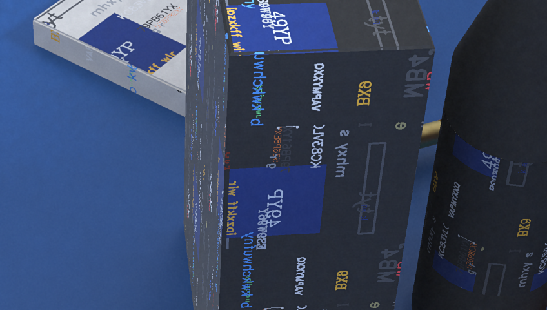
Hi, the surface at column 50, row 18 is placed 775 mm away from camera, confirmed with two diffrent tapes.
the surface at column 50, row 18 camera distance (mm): 775
